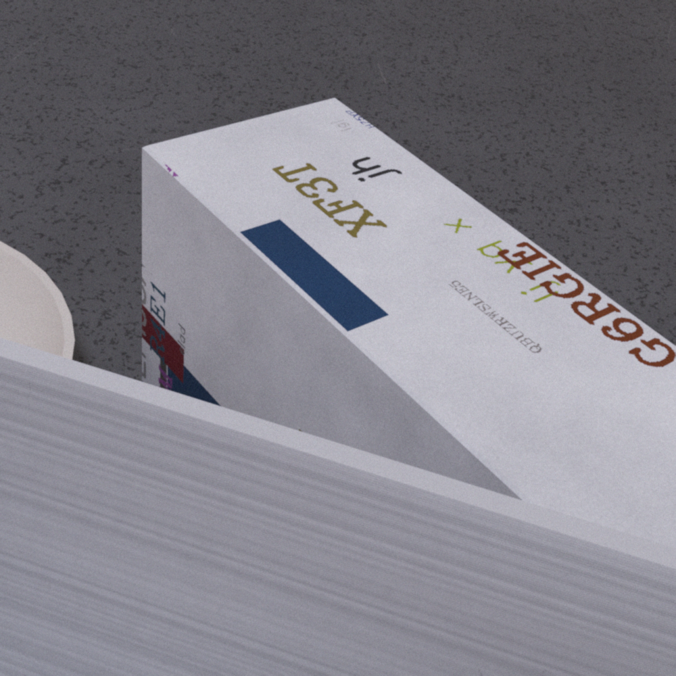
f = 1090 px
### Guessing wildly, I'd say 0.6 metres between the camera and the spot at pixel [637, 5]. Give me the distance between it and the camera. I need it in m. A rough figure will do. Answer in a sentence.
Relative to the camera, the spot at pixel [637, 5] sits at a depth of 0.69 metres.

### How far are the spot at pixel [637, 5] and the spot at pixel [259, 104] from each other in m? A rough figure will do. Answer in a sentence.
The vector from the spot at pixel [637, 5] to the spot at pixel [259, 104] has a length of 0.3 metres.

